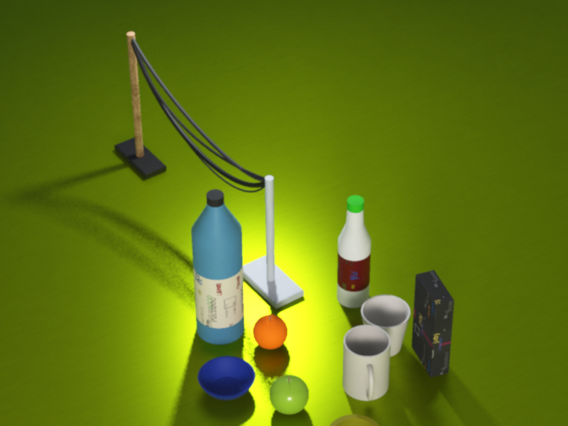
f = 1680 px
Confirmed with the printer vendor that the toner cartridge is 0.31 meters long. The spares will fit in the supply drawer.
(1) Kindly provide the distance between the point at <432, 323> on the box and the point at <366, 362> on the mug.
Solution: 0.13 meters
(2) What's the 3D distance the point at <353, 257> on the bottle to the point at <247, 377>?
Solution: 0.29 meters
